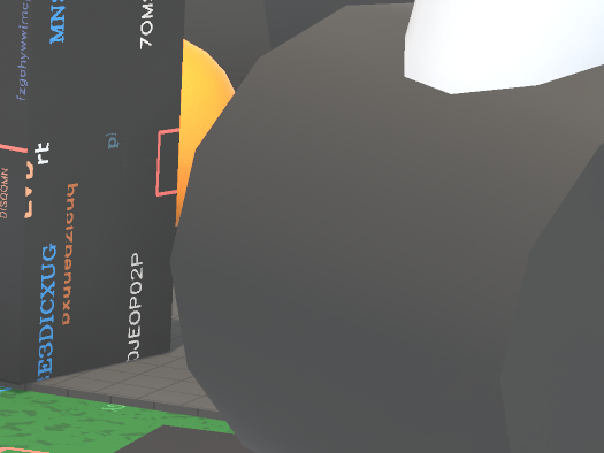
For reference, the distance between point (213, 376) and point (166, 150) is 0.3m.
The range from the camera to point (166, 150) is 0.817m.
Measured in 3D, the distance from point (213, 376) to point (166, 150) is 0.3m.
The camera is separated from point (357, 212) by 0.485m.
